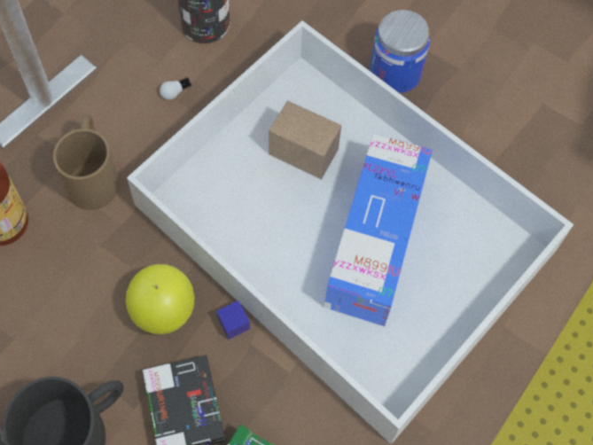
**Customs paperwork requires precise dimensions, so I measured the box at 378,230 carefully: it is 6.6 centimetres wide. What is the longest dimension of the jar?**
about 9.3 centimetres

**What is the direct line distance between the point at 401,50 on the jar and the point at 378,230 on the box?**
about 21.4 centimetres

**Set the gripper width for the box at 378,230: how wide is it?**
6.6 centimetres

